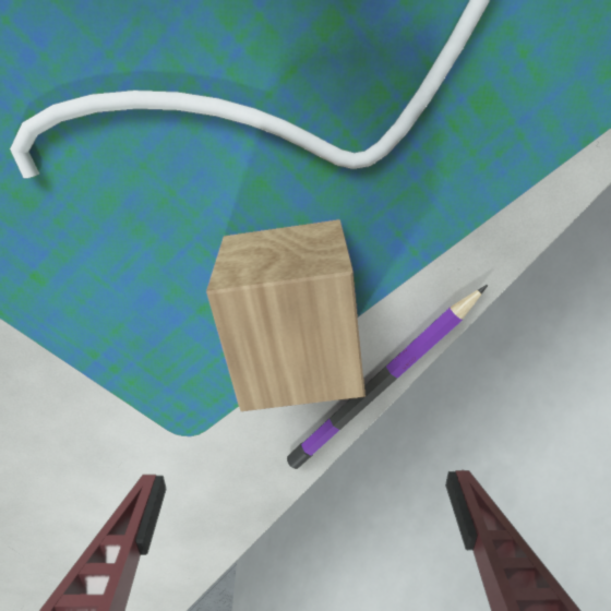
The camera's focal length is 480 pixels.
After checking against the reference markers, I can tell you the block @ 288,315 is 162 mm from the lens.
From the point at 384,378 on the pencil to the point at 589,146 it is 128 mm.
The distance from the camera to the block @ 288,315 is 162 mm.
